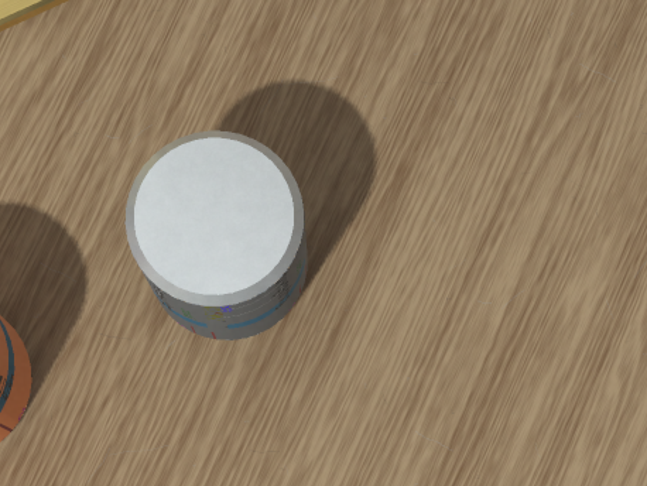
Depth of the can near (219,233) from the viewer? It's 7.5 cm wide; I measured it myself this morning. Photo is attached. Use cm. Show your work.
Physical size ~ 7.5 cm (your figure)
Opposite edges: (128, 242), (304, 229)
Size in pixels = sqrt((304 - 128)**2 + (242 - 229)**2) = 176 px
Focal length ~ 1900 px
Distance = focal length * physical size / size in pixels = 1900 * 7.5 / 176 = 81.0 cm
